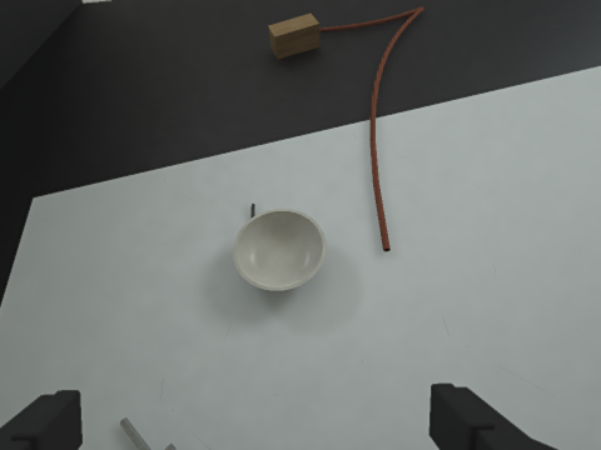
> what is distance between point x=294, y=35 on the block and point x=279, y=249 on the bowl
About 13.2 inches
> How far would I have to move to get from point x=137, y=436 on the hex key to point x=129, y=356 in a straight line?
About 2.4 inches
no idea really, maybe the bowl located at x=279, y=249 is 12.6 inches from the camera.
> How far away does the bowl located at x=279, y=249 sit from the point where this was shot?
About 12.3 inches
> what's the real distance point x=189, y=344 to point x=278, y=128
About 10.6 inches
